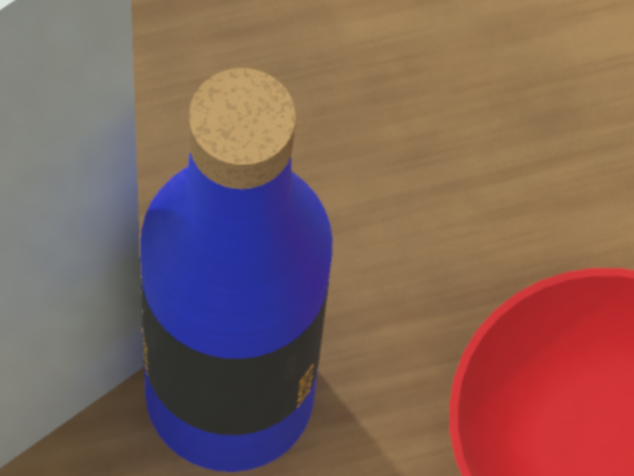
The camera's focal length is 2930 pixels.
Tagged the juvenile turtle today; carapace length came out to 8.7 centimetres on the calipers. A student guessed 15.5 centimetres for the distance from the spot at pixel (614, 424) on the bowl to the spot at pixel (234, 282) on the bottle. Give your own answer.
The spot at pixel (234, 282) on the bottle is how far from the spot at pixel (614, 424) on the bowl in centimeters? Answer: about 20.7 centimetres
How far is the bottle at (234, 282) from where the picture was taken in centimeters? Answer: about 88.4 centimetres
